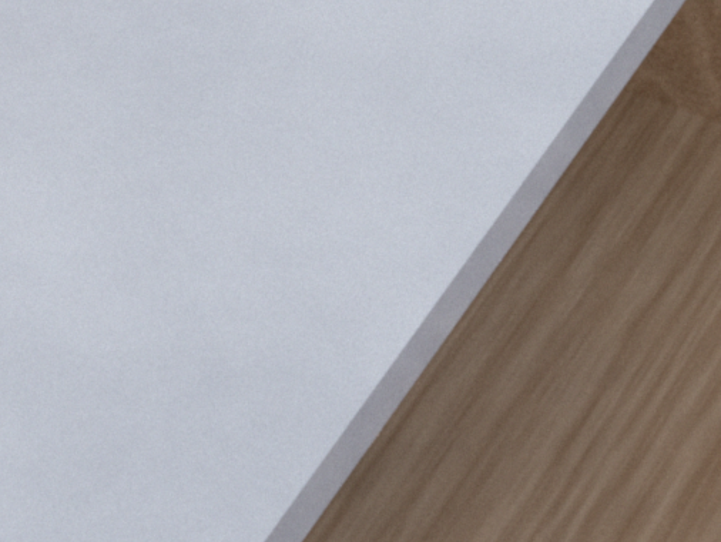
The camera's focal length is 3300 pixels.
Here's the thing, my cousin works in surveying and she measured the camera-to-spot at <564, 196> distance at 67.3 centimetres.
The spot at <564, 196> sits 67.3 centimetres from the camera.
